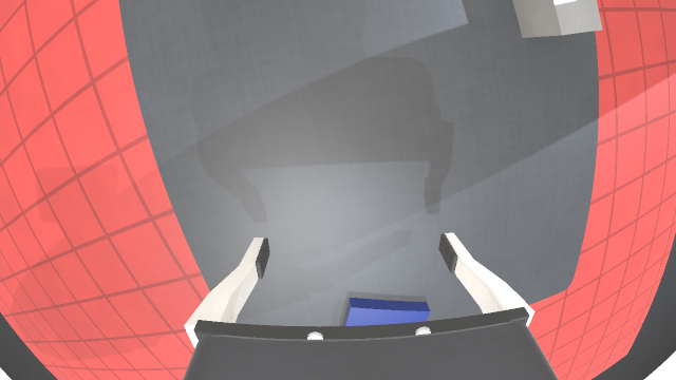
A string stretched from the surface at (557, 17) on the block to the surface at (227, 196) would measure 7.7 in.
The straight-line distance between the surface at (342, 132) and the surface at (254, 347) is 4.3 in.
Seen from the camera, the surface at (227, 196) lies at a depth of 6.5 in.
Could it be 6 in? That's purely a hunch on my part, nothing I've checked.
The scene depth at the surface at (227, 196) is 6.5 in.
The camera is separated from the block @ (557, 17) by 4.1 in.
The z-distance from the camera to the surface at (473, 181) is 6.6 in.
